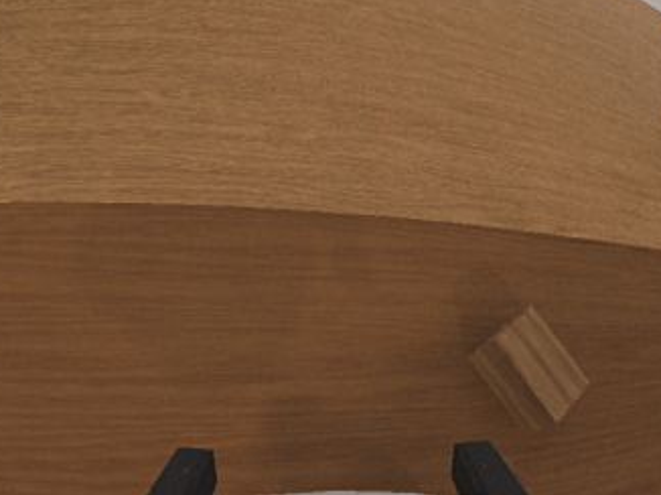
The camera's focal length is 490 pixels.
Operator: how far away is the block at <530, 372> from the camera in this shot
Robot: about 0.171 m
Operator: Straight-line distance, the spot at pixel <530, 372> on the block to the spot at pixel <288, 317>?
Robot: about 0.095 m
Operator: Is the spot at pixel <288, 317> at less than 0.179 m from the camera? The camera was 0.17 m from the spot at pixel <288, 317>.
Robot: yes
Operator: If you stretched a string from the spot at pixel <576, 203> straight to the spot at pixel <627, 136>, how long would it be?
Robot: about 0.789 m
